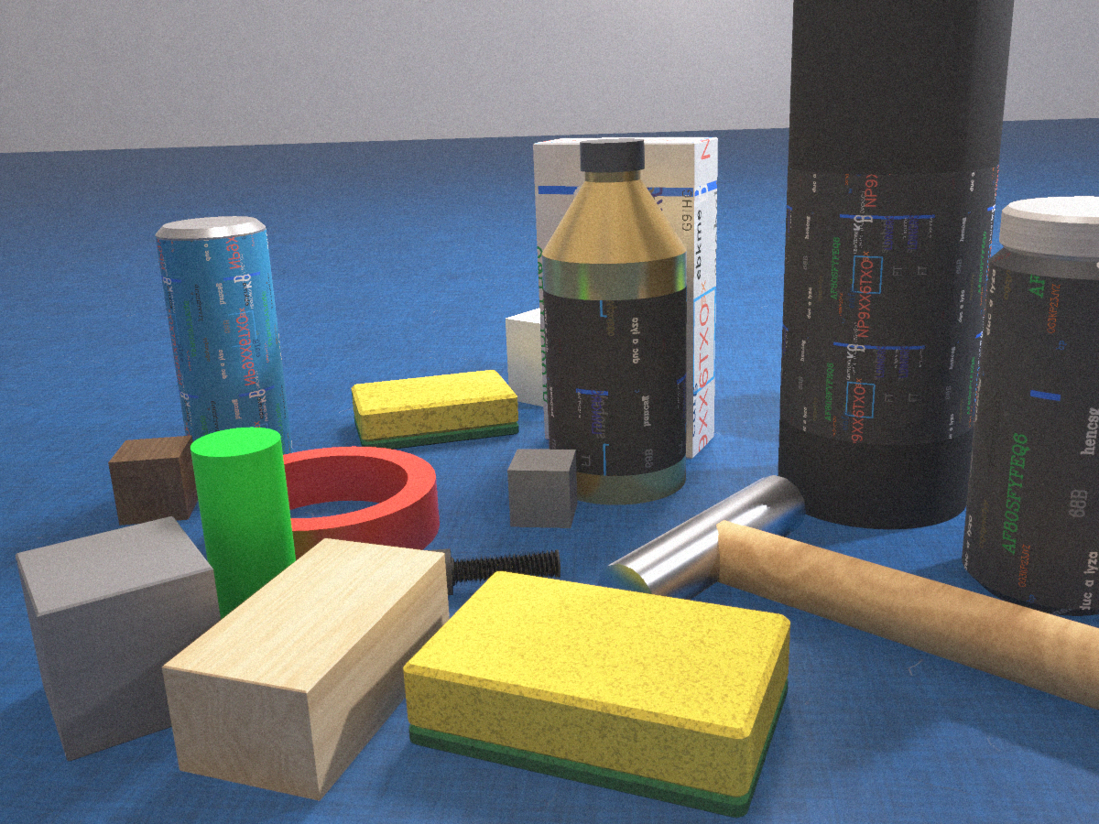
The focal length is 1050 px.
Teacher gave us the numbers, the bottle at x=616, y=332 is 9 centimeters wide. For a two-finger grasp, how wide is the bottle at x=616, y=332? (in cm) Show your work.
Actual size = 9.0 cm, as given
Answer: 9.0 cm
